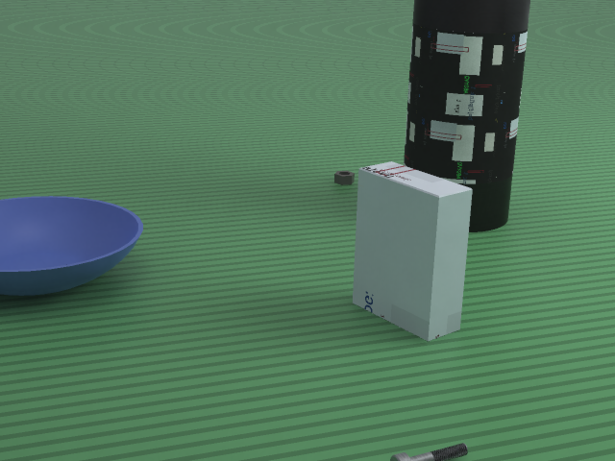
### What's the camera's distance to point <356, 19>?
1897 millimetres

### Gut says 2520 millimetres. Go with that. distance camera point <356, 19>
1897 millimetres

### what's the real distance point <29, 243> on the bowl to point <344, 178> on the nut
294 millimetres

